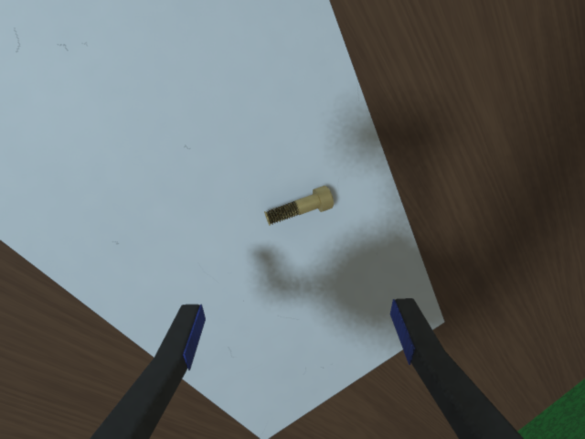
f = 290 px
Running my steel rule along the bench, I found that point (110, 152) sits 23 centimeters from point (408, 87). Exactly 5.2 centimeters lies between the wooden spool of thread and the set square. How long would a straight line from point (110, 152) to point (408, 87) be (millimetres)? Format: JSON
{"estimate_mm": 230}
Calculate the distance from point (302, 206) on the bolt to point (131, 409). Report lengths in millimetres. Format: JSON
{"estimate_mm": 165}
